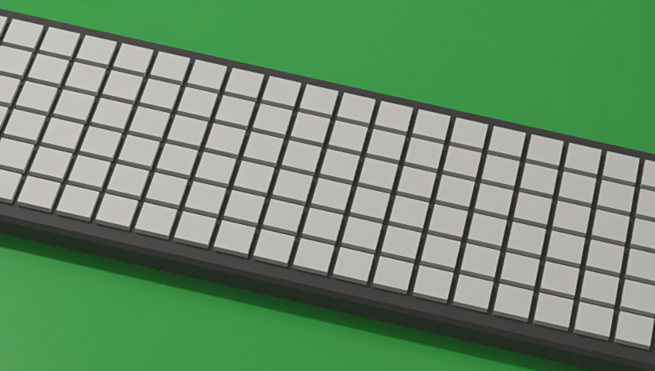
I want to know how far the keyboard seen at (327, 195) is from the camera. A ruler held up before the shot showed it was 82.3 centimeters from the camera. 82.3 centimeters
